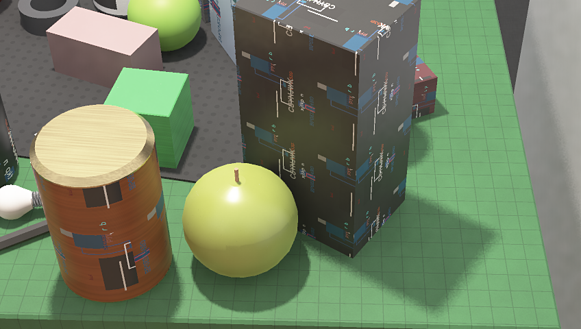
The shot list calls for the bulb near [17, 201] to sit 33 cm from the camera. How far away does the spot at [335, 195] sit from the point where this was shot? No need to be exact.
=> 61 cm
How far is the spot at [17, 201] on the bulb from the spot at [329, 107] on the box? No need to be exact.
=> 24 cm
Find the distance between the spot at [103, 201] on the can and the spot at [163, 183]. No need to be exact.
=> 15 cm
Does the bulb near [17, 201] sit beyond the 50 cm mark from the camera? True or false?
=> True
